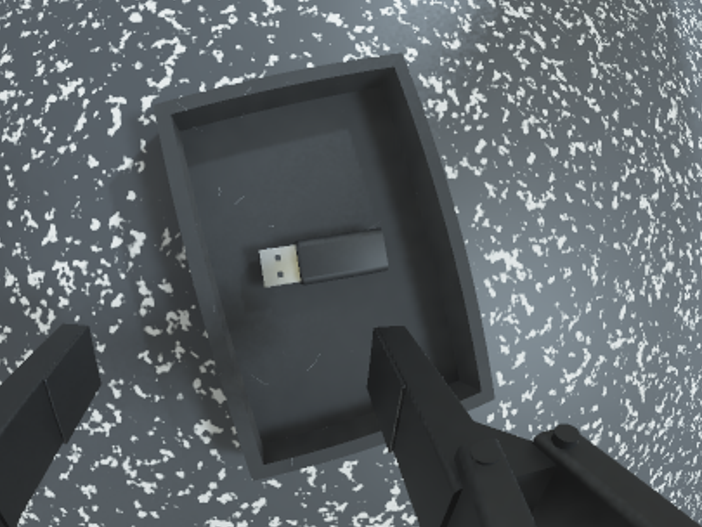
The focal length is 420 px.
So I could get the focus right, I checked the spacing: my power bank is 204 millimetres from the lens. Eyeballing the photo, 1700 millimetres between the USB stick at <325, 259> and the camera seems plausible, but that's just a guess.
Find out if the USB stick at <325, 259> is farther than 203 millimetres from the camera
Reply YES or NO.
NO.

